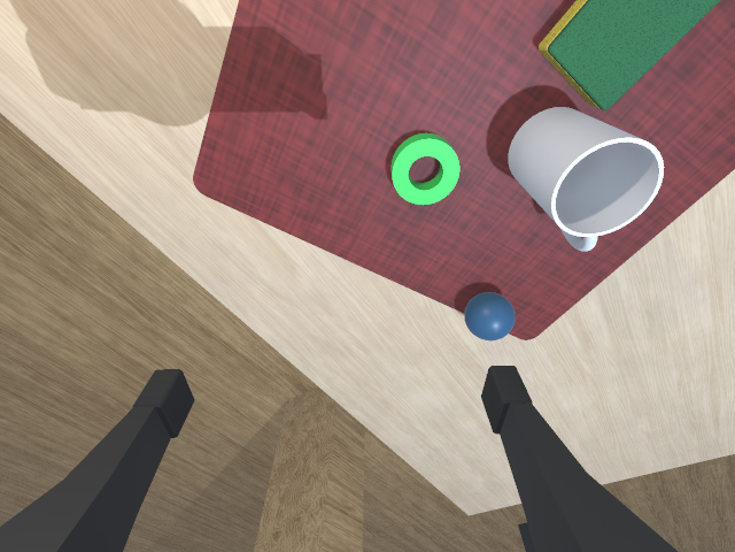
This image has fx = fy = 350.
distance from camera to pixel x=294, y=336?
I'd estimate 0.479 m.
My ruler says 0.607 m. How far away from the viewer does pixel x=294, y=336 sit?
The answer is 0.607 m.
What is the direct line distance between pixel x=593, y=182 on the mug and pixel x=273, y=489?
Straight line: 1.926 m.
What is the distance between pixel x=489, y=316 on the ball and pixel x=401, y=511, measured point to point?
3.356 m
